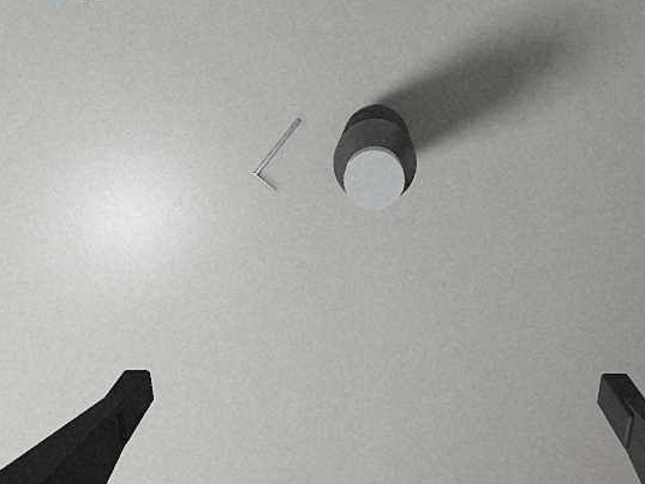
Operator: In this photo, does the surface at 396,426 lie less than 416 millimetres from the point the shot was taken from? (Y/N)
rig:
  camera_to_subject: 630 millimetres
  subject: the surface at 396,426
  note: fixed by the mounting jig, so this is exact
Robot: N
